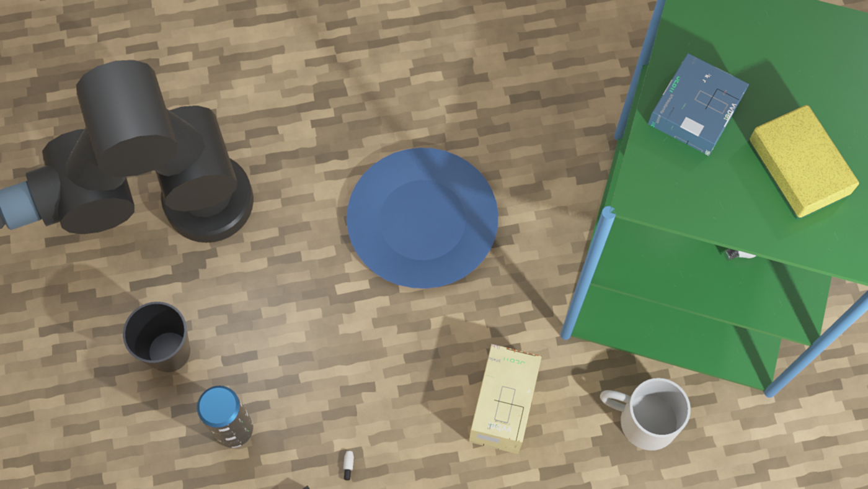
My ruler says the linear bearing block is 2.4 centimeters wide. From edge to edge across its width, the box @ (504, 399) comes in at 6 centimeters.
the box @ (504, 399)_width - 6 centimeters
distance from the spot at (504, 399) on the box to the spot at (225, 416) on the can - 32 centimeters
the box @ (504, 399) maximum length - 12 centimeters
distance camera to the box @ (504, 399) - 144 centimeters
